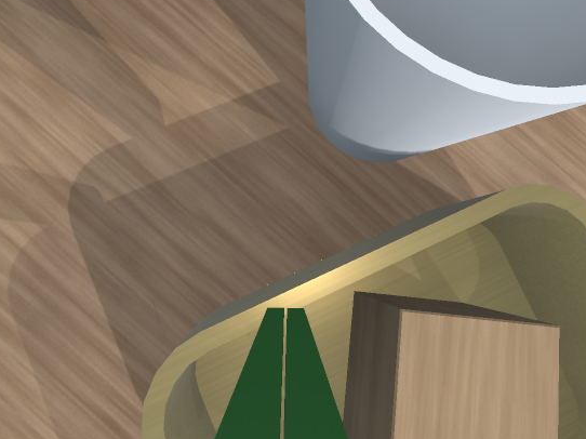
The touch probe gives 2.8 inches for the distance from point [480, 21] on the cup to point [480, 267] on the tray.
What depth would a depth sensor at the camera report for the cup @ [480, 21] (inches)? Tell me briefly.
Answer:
3.9 inches.
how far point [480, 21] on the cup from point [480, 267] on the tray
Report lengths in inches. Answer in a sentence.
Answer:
It's 2.8 inches.
